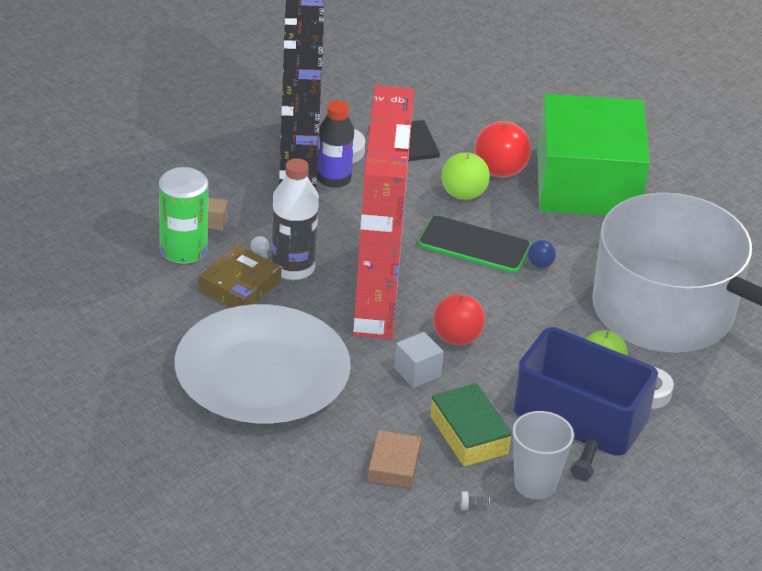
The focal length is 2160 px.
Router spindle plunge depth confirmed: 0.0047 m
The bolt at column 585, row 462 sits 2.7 m from the camera.
